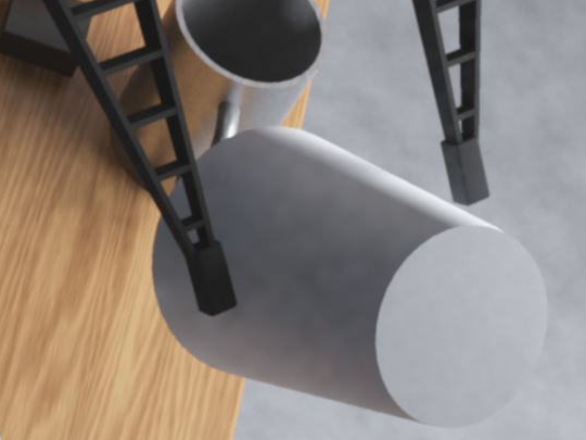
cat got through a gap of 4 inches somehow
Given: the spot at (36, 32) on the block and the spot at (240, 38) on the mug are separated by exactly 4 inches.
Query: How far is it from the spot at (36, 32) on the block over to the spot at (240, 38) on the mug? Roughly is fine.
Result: 4 inches
